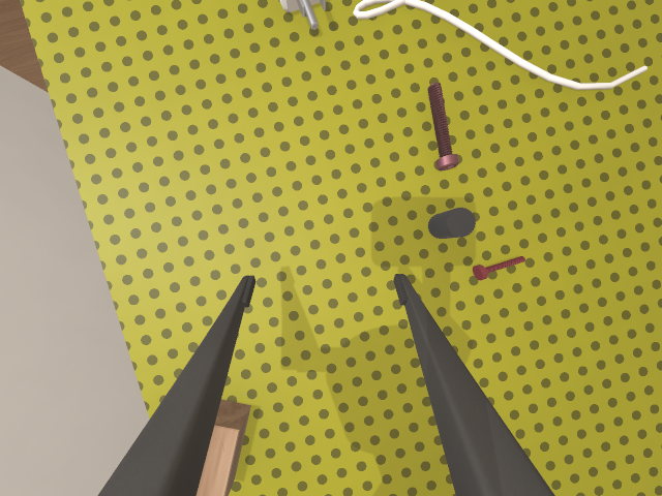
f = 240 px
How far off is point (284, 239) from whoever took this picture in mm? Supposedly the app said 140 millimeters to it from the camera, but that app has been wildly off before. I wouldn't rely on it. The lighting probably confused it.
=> 151 millimeters
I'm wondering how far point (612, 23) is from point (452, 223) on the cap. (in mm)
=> 187 millimeters
